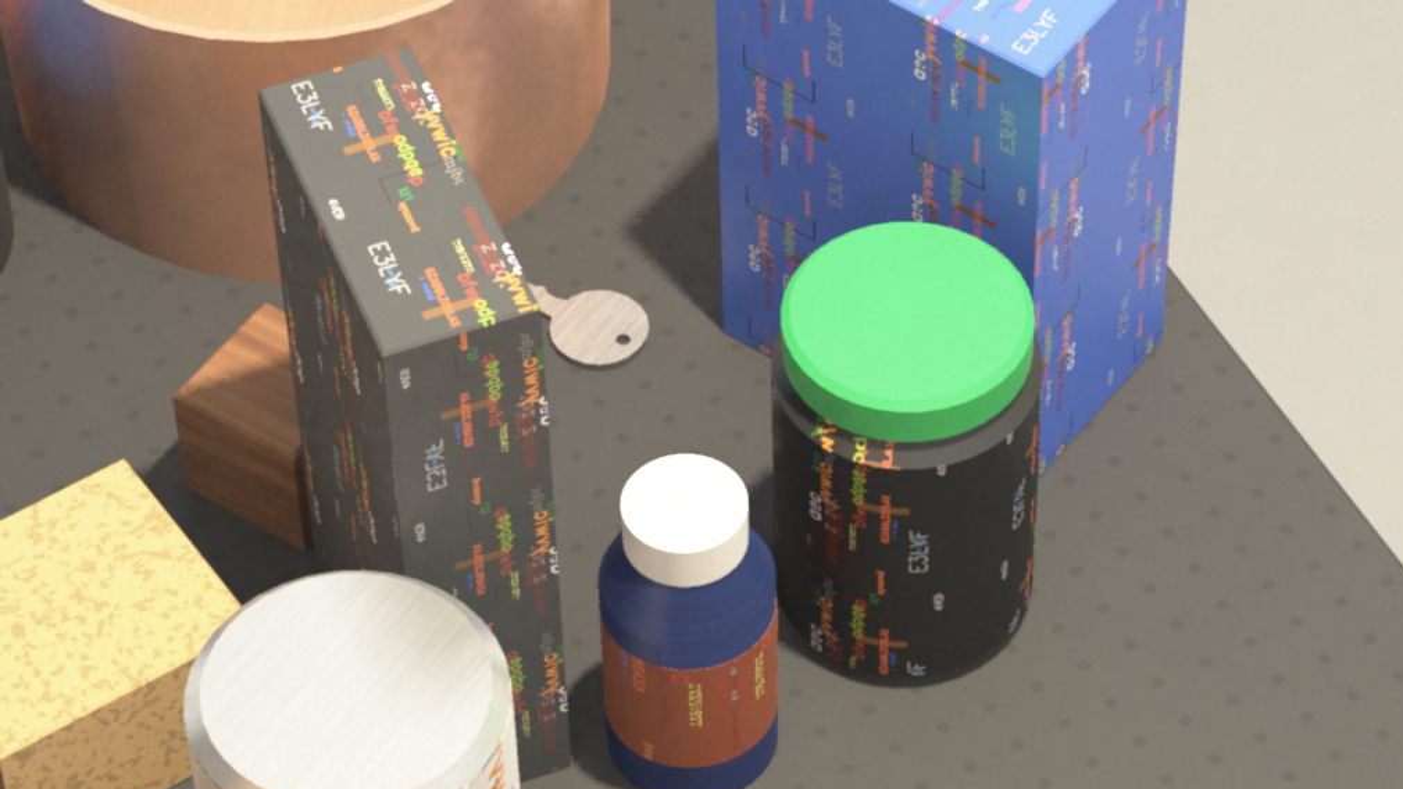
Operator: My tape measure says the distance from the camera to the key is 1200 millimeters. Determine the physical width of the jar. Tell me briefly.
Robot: 56 millimeters
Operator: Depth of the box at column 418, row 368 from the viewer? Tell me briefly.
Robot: It's 1008 millimeters away.
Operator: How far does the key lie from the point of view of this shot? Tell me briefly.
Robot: That's given as 1200 millimeters.
